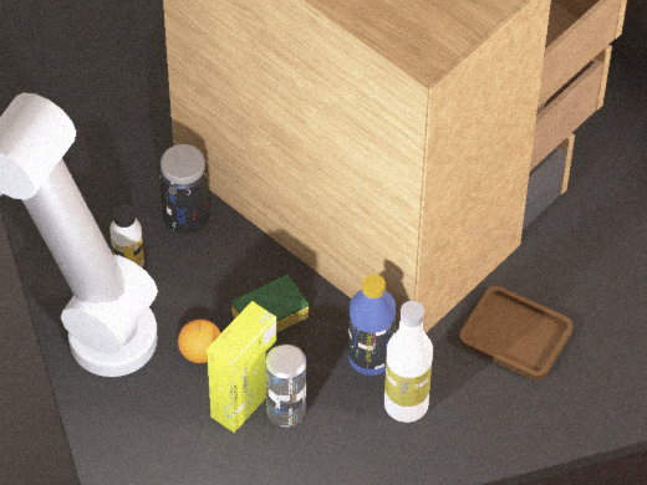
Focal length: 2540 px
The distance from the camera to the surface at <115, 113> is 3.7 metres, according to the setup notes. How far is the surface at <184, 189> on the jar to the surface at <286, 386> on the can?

0.35 metres

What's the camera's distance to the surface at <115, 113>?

3.7 metres

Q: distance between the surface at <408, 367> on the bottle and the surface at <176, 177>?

0.44 metres

